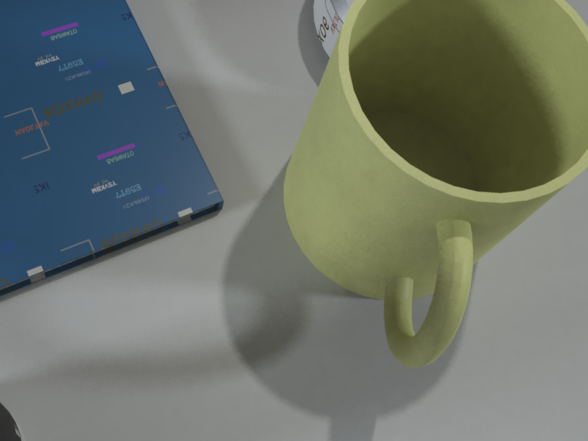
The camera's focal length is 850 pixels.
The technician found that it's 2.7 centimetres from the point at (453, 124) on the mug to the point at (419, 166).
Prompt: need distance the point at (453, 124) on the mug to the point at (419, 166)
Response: 2.7 centimetres

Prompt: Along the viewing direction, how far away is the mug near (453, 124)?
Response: 43.2 centimetres

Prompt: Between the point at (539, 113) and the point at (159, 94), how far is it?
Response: 18 centimetres

